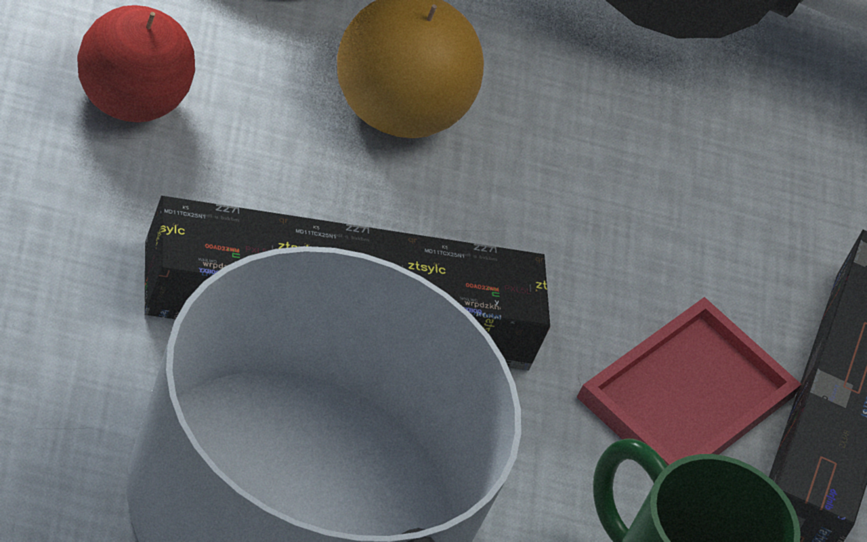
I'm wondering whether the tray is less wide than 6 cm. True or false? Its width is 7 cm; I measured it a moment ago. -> false
